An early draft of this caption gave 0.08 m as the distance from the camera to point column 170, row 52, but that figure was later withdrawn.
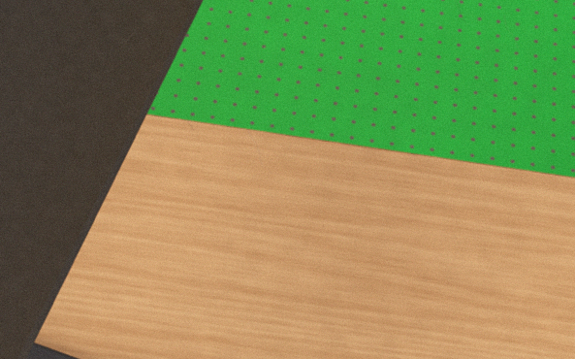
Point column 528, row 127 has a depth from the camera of 1.57 m.
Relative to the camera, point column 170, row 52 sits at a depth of 0.52 m.
